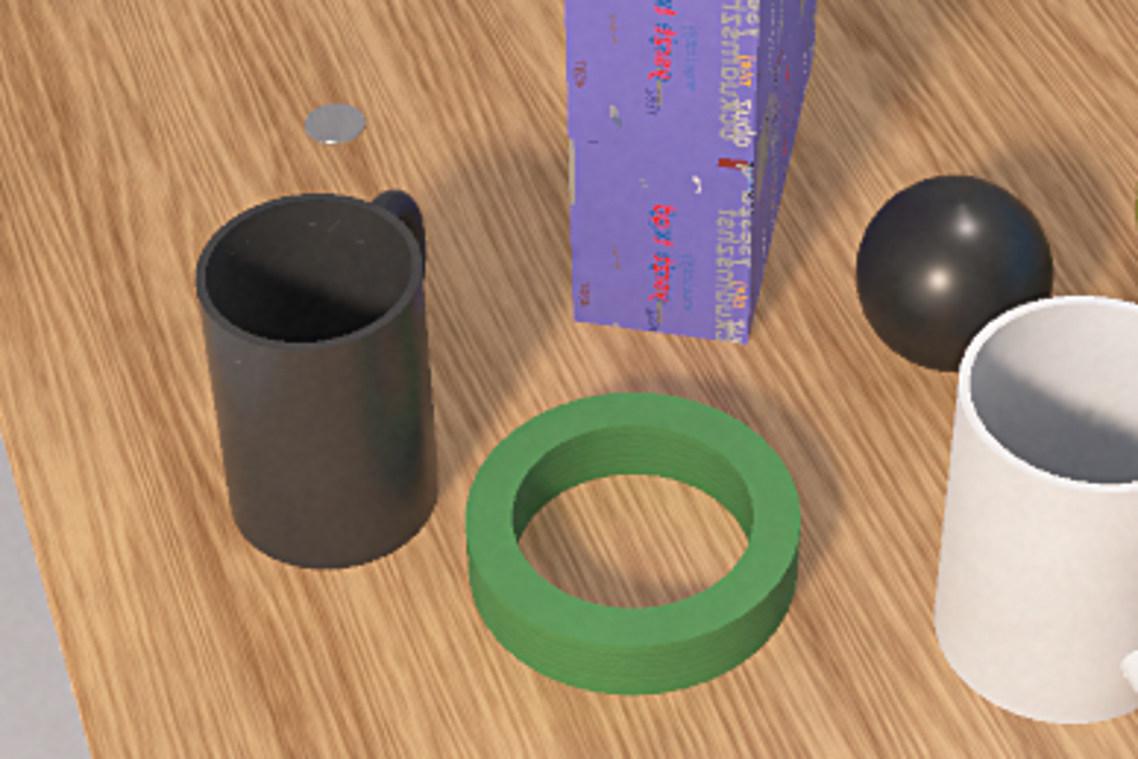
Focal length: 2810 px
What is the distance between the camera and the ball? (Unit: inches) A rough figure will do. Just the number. 36
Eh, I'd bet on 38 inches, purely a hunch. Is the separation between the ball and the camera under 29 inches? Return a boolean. false
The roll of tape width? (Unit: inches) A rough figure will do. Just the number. 4
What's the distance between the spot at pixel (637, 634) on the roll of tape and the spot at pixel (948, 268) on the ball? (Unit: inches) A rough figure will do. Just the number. 6
